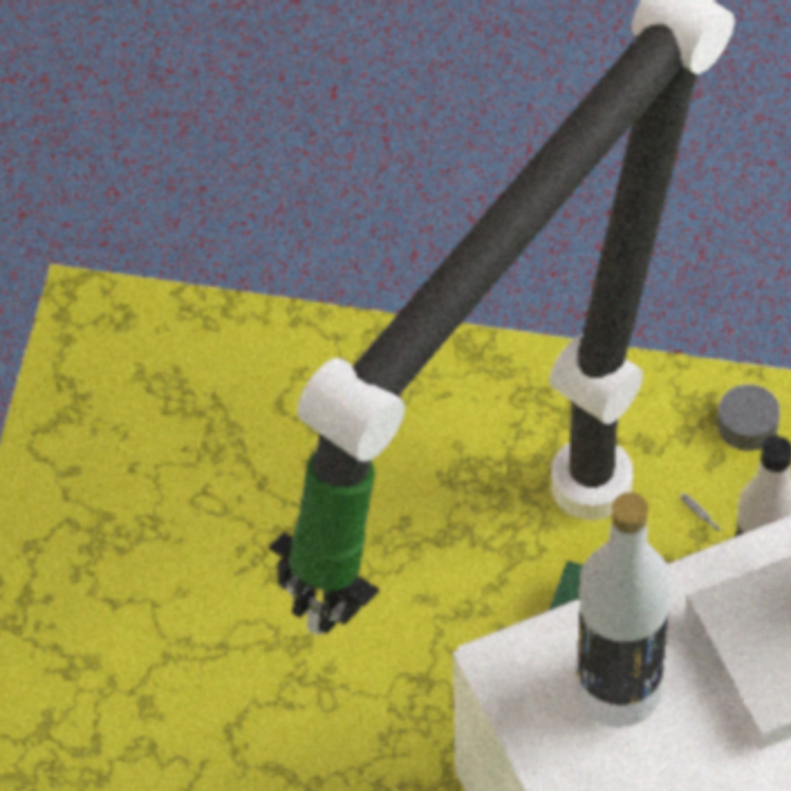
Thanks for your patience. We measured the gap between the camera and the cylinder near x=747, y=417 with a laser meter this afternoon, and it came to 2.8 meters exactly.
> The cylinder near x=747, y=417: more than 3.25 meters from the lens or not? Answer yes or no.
no
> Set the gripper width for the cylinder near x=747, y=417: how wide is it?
roughly 0.04 meters
